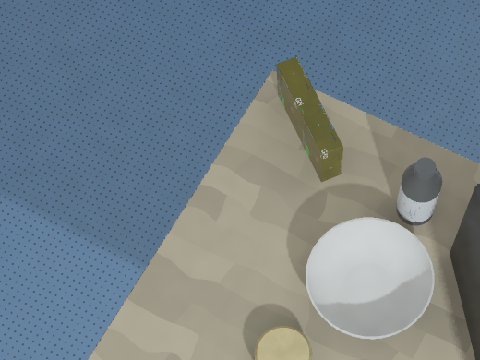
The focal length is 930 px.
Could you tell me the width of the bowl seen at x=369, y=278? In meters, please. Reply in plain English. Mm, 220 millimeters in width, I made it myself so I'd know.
You said it's 0.22m.

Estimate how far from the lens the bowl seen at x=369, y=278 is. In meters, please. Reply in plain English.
1.66m from the camera.

